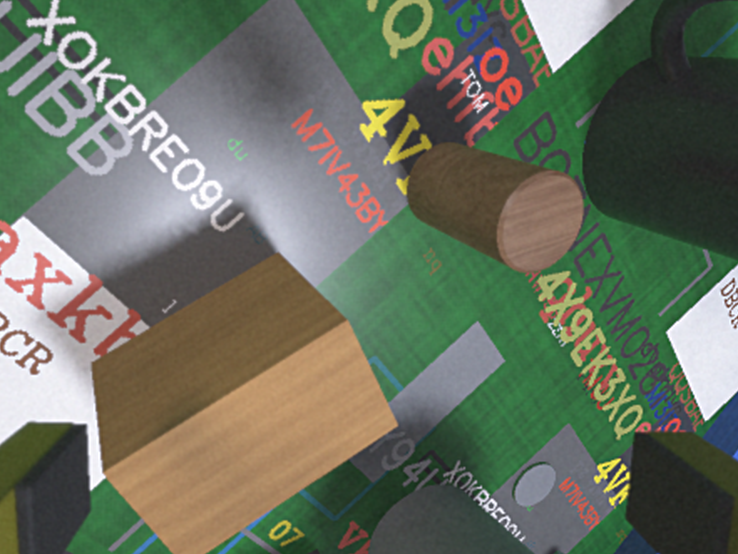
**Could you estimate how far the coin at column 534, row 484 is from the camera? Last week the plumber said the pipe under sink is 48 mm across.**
That's 301 mm.

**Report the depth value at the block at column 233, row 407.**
146 mm or so.

